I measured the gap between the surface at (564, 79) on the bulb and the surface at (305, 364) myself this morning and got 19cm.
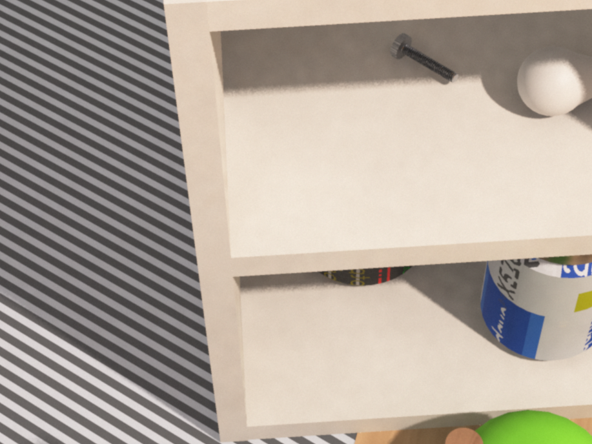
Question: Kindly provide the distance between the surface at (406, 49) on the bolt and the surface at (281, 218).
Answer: 9.5cm.

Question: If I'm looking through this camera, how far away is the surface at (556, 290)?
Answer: 59.9cm.

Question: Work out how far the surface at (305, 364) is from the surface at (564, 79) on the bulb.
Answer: 19cm.

